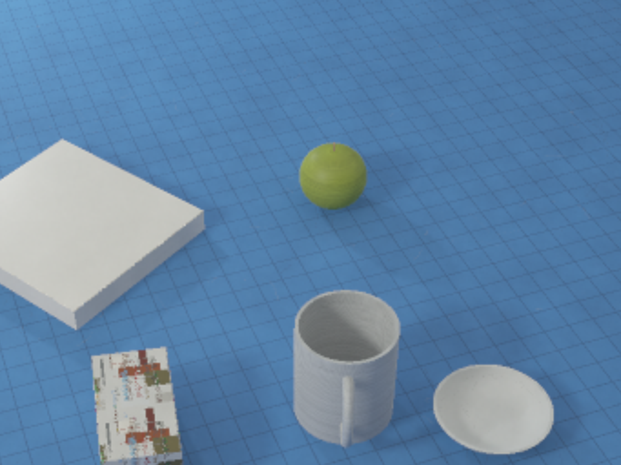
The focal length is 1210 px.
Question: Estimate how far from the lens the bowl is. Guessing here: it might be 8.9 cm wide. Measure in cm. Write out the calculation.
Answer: Real size: about 10.4 cm
Endpoints: (434, 410), (552, 410)
Apparent size = 552 - 434 = 118 px
Depth = focal length * real size / apparent size = 1210 * 10.4 / 118 = 106.6 cm
